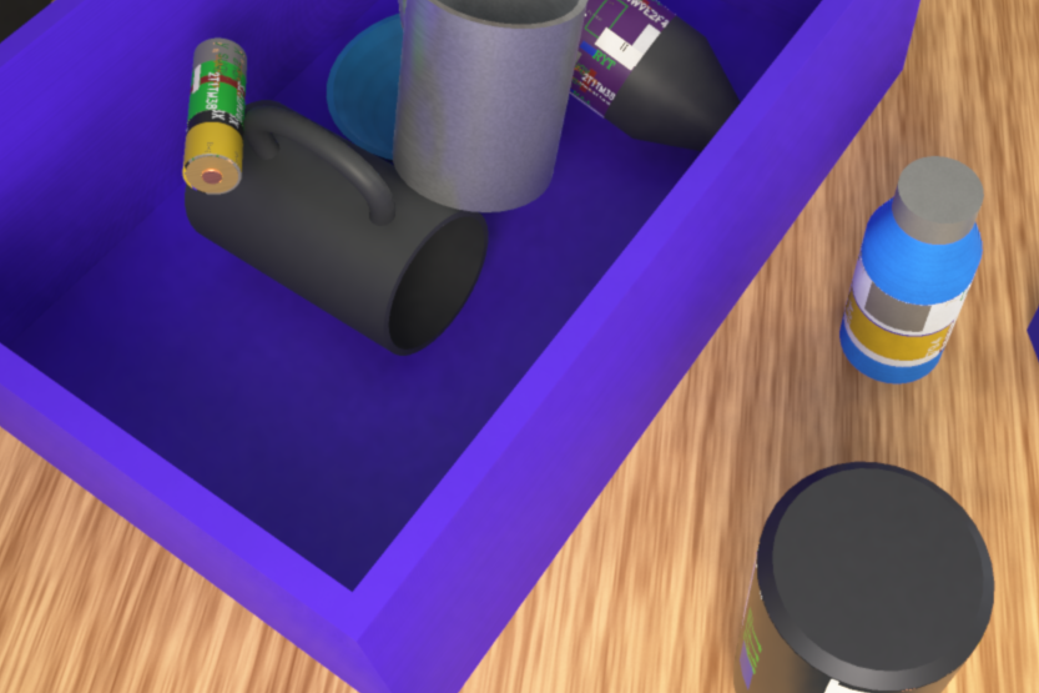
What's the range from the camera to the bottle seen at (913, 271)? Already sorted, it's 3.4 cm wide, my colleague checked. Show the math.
Physical size = 3.4 cm, as given
Endpoints: (861, 248), (967, 290)
Apparent size = √((967 - 861)² + (290 - 248)²) = 114 px
Focal length ≈ 1210 px
Depth = focal length × physical size / apparent size = 1210 × 3.4 / 114 = 36.1 cm
